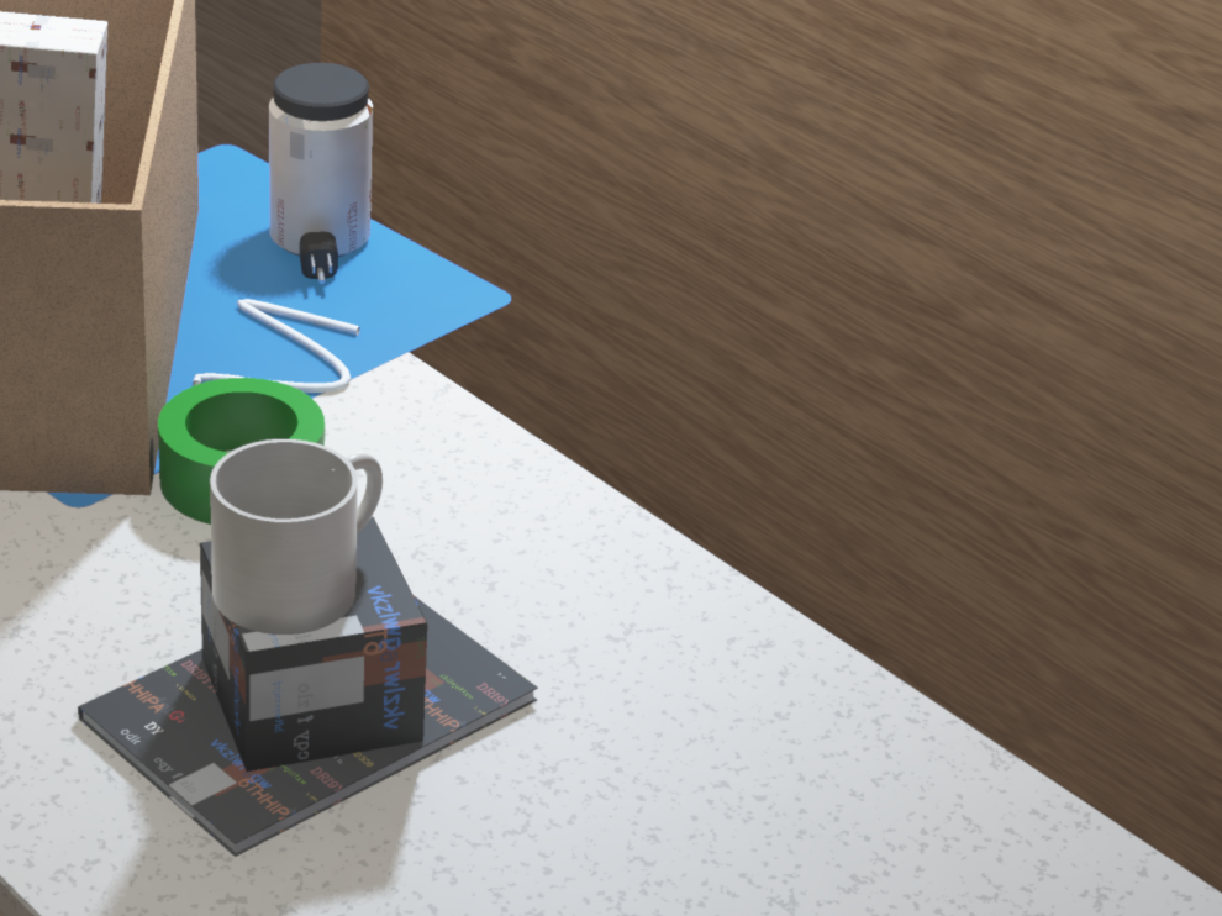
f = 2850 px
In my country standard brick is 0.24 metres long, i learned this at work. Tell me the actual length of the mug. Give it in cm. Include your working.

Distance ≈ 165.7 cm
Opposite edges: (296, 440), (296, 633)
Size in the image = 633 - 440 = 193 px
Real size = distance × size in the image / focal length = 165.7 × 193 / 2850 = 11.2 cm
